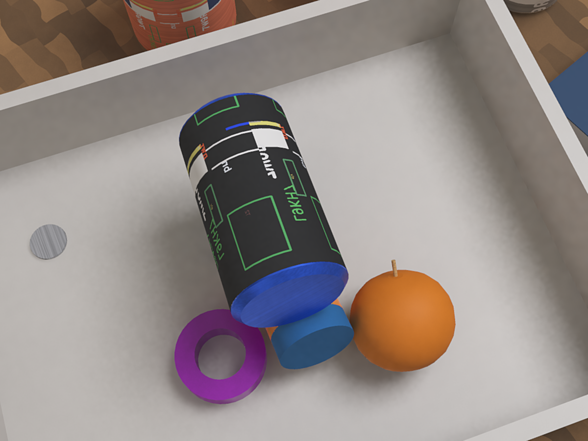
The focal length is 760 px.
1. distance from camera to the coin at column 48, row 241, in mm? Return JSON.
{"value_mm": 518}
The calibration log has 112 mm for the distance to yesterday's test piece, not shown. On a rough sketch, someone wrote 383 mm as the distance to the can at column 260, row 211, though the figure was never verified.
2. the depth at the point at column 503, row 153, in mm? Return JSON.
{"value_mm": 541}
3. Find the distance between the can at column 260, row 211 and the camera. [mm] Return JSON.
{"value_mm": 393}
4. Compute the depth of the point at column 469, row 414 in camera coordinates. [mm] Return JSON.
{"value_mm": 477}
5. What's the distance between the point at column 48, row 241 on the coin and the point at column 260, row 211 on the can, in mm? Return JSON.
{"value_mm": 196}
